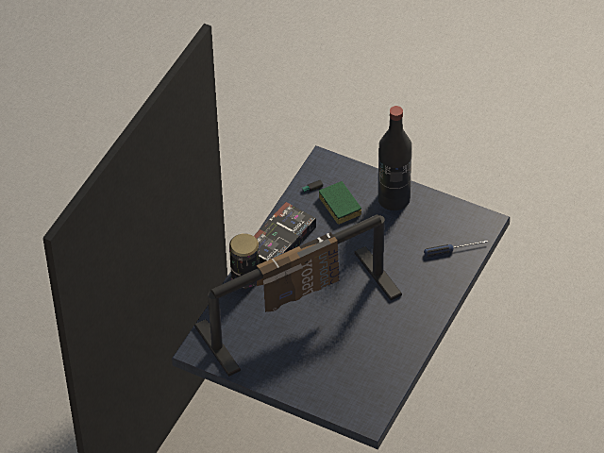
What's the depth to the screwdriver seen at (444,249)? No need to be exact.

about 5.1 m

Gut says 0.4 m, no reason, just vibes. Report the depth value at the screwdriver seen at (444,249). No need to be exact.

about 5.1 m

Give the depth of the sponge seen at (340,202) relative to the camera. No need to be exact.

about 5.2 m

